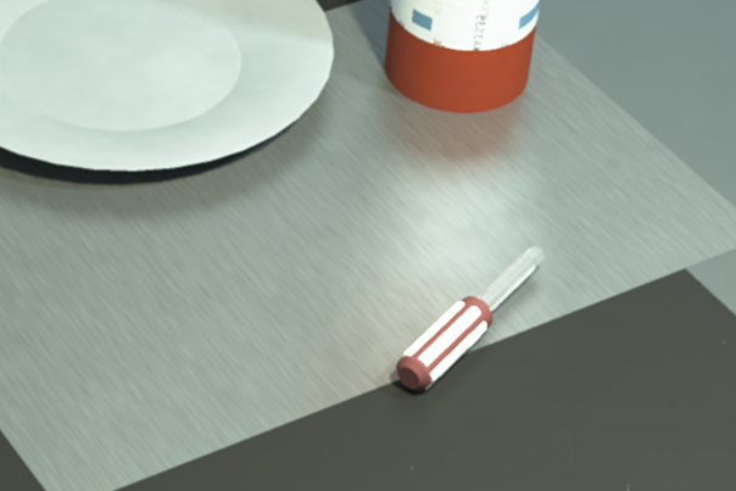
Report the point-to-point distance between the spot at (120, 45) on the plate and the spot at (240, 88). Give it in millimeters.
roughly 73 millimetres
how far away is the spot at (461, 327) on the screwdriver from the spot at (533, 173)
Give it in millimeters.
roughly 147 millimetres
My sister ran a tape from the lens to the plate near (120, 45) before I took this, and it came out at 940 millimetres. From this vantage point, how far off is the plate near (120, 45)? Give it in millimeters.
940 millimetres
